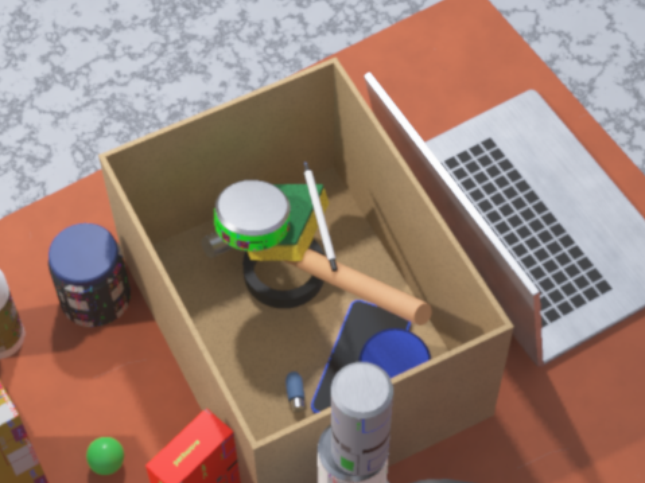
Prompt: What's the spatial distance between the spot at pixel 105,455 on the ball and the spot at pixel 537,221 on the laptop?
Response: approx. 0.61 meters

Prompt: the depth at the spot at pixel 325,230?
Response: approx. 1.67 meters

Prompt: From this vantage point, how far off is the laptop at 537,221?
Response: approx. 1.84 meters

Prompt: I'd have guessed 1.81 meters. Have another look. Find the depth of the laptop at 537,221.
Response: approx. 1.84 meters

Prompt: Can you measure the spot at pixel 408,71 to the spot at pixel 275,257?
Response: approx. 0.41 meters

